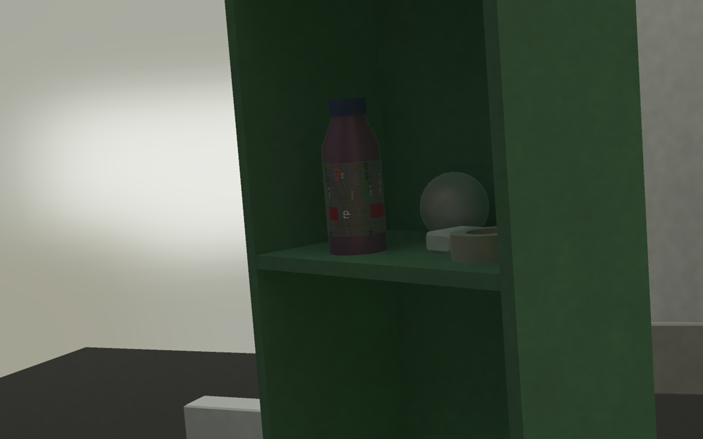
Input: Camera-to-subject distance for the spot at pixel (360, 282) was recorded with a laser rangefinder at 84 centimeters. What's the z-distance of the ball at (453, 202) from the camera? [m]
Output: approximately 0.733 m
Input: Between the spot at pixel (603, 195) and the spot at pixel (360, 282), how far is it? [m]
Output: approximately 0.248 m
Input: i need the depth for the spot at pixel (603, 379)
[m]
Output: approximately 0.658 m
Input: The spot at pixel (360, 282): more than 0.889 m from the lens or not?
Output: no
